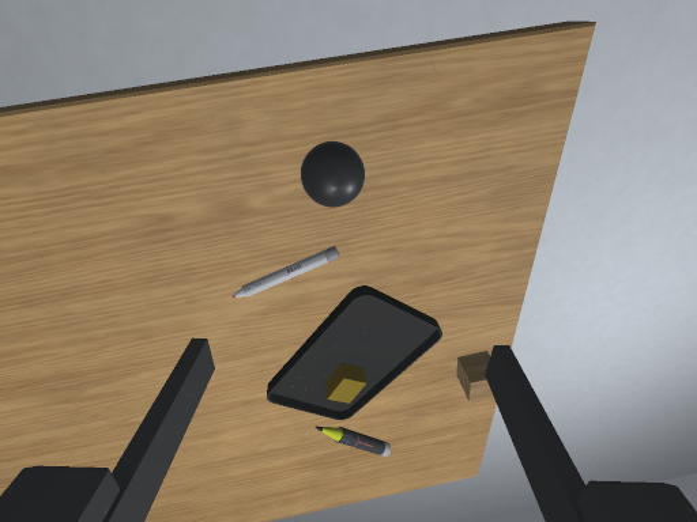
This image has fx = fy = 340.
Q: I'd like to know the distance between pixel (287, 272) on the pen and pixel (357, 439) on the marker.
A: approx. 29.1 cm
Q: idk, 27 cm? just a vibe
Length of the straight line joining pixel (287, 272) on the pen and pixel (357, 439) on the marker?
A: approx. 29.1 cm
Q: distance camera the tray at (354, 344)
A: approx. 36 cm
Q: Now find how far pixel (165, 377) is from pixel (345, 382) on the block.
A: approx. 18.4 cm
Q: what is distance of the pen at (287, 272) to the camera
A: approx. 28.5 cm
